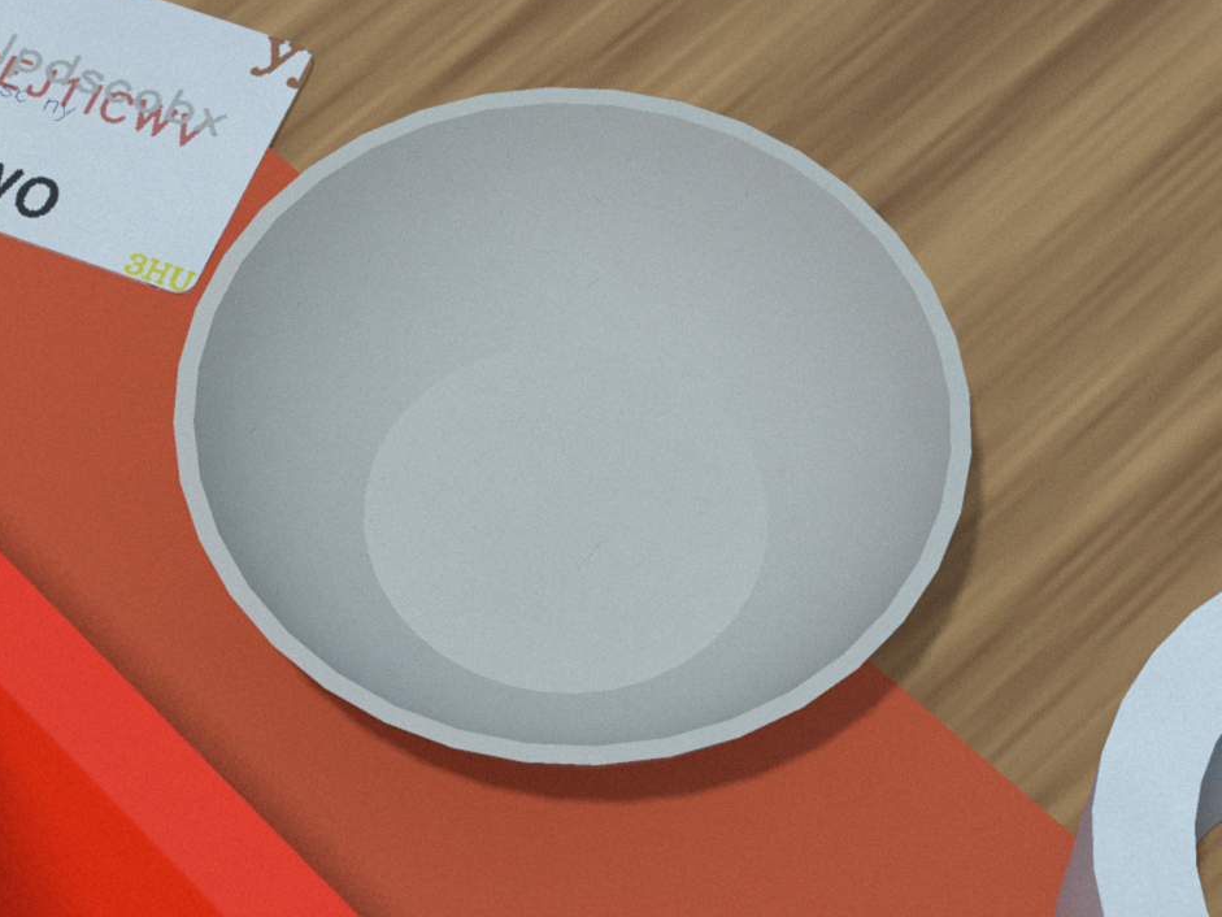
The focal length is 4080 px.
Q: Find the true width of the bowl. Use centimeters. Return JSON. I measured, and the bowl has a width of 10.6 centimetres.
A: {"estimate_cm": 10.6}
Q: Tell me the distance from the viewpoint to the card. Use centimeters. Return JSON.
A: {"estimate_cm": 61}
